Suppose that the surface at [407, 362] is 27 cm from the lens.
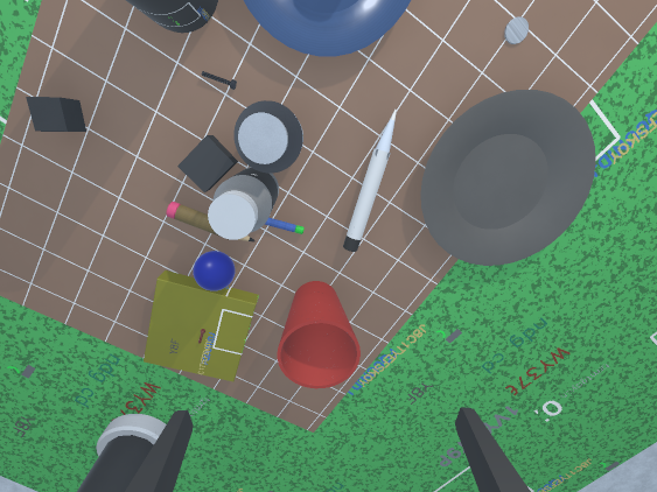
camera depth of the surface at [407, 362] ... 27 cm
